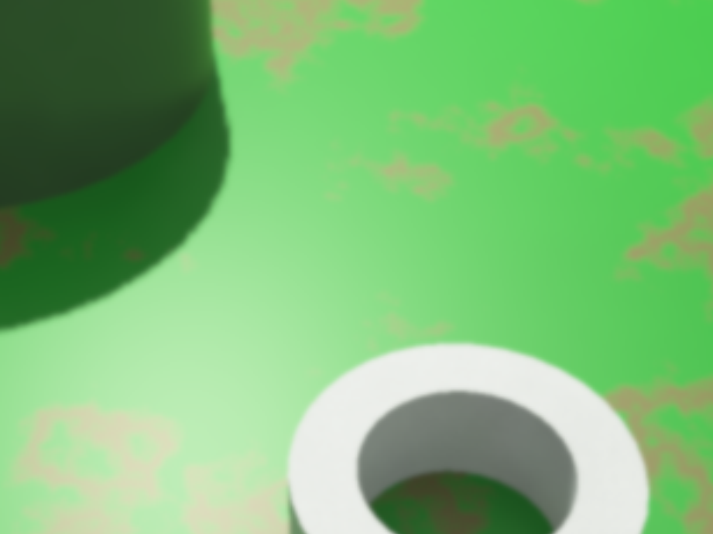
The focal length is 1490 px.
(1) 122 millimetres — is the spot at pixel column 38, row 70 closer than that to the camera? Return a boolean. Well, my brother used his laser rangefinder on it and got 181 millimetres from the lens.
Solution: False
